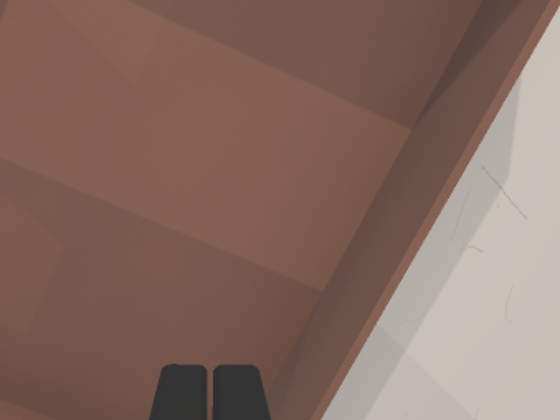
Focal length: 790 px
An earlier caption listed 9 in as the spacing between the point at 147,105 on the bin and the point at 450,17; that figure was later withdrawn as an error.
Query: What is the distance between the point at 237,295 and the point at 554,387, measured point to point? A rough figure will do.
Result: 6 in.
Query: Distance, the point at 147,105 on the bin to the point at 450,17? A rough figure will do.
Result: 4 in.
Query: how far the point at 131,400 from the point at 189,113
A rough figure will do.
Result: 5 in.
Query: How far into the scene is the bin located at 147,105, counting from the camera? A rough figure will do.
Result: 11 in.
